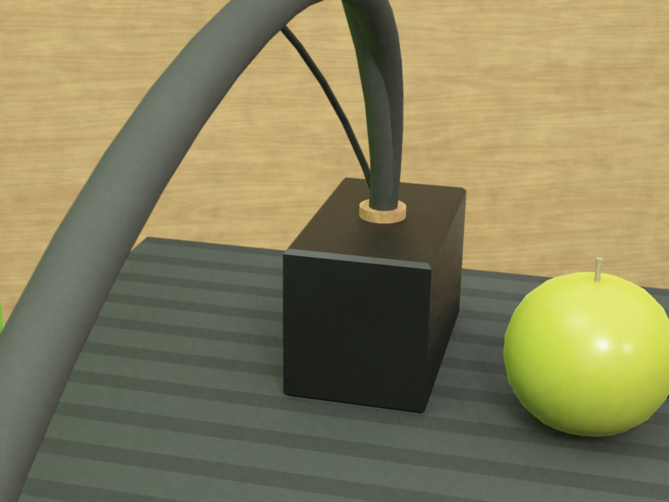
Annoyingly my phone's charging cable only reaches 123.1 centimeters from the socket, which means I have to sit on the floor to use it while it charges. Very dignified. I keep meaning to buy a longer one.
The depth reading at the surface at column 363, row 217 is 51.2 centimeters.
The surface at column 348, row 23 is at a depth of 42.9 centimeters.
